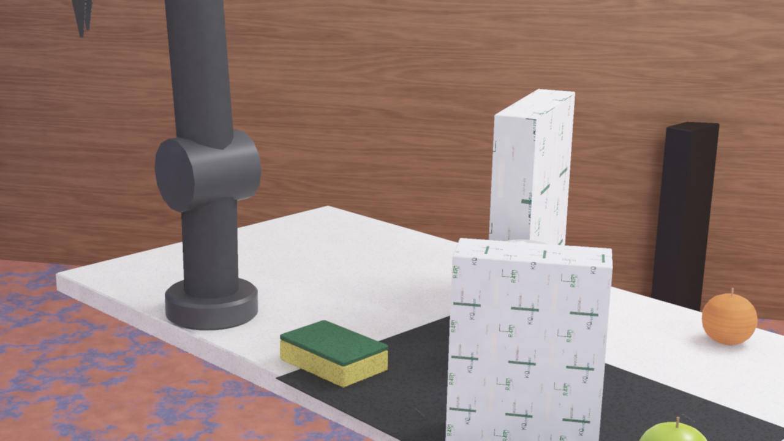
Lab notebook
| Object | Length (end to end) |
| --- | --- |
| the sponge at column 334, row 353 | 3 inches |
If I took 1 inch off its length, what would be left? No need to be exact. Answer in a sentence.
It works out to 2 inches.
